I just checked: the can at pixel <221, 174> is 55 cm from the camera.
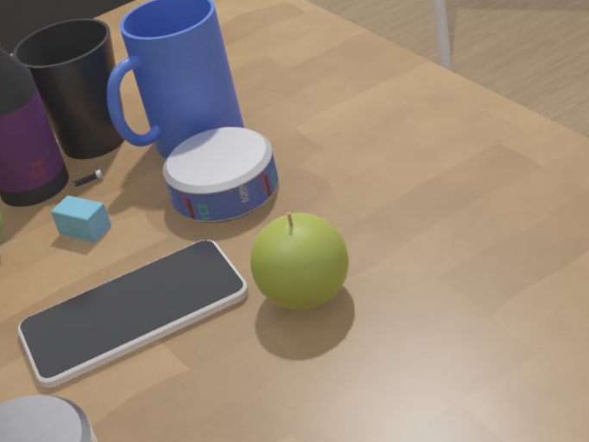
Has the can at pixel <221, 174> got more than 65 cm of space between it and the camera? No
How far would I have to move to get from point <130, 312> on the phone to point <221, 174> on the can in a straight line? Roughly 9 cm
